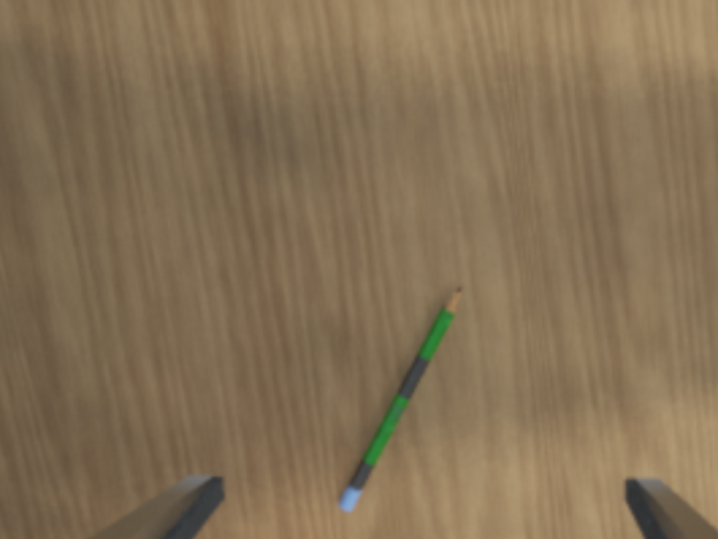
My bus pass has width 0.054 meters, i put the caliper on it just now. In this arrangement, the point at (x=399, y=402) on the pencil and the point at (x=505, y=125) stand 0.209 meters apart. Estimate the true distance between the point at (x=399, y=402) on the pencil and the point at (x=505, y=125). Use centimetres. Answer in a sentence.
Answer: The stated value is 20.9cm.
